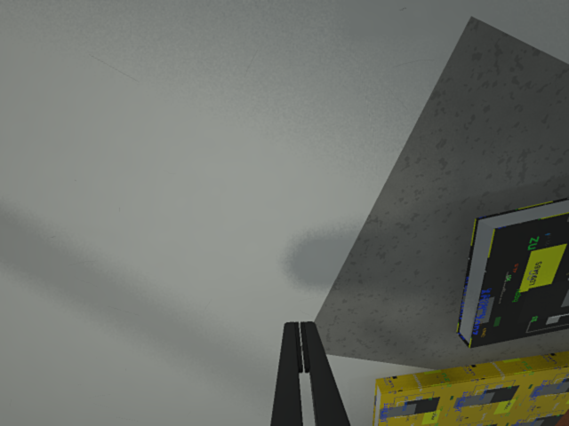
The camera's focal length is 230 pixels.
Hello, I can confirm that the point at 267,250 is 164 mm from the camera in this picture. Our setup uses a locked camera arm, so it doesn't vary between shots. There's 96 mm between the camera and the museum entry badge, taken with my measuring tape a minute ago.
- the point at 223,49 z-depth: 111 mm.
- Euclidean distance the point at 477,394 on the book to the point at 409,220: 241 mm.
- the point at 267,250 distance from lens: 164 mm.
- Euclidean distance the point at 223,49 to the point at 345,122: 73 mm.
